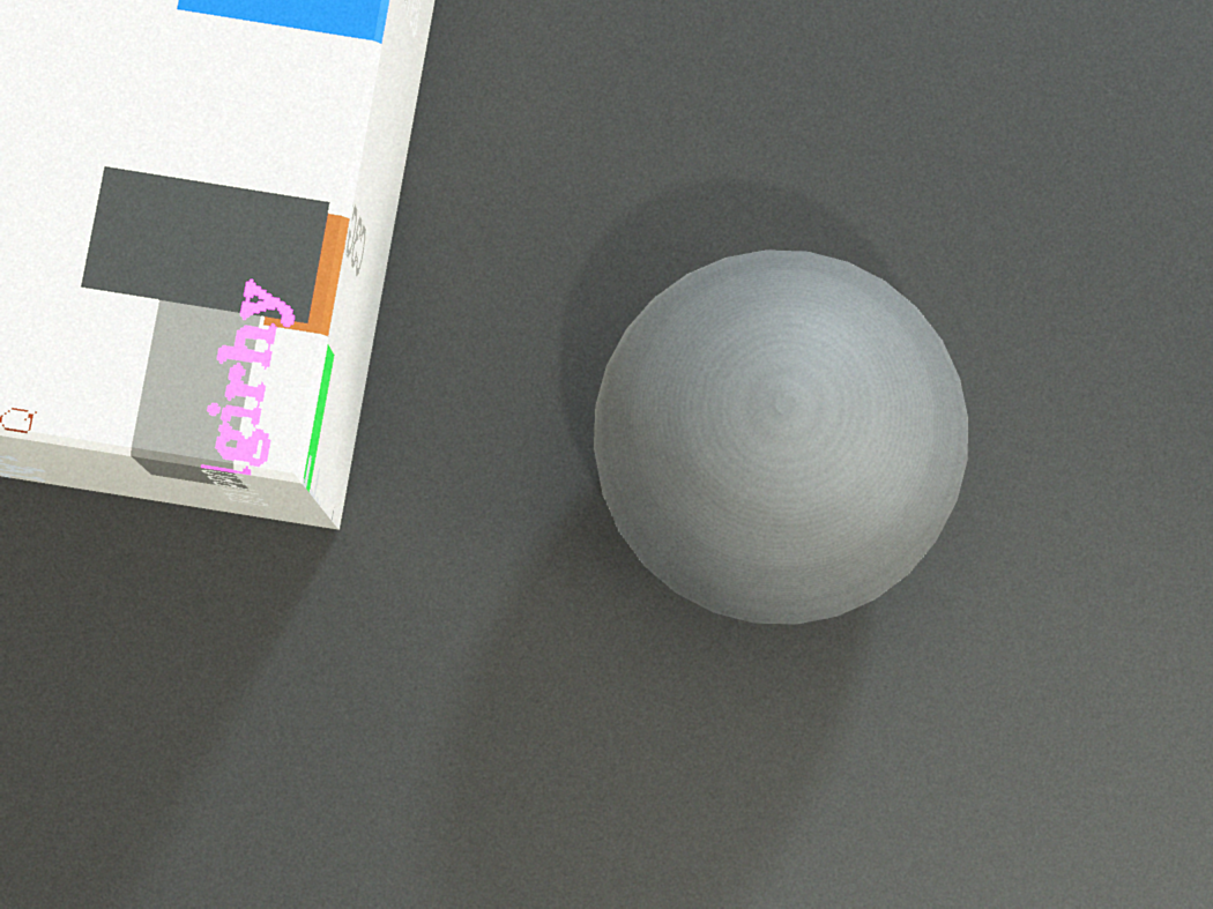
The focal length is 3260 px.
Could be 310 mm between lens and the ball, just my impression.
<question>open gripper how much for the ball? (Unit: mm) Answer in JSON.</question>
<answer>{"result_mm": 39}</answer>
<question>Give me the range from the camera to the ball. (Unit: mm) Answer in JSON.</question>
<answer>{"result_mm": 326}</answer>
